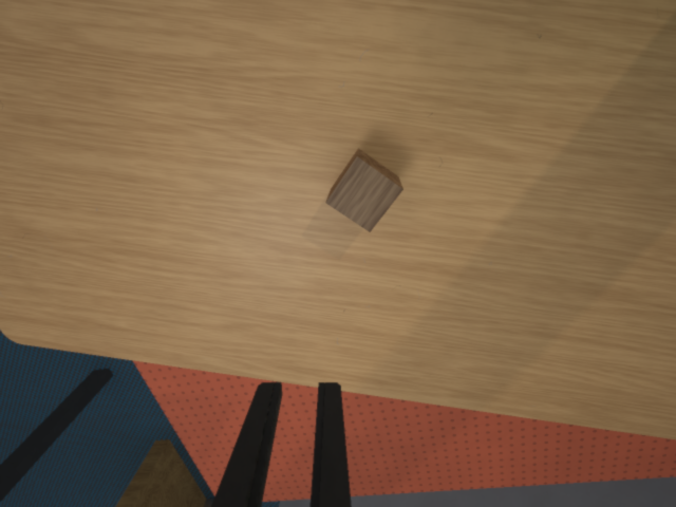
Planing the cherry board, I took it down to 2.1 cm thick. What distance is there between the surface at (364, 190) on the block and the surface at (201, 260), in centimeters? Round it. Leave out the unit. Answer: 14
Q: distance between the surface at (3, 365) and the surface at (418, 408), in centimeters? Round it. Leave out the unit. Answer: 209
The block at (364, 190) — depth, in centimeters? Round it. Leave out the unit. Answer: 19
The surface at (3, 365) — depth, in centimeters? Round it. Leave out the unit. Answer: 159
